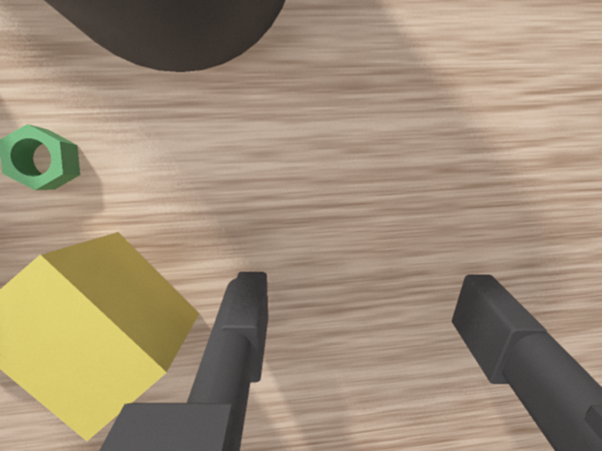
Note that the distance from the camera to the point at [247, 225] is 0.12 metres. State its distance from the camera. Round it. 0.12 metres
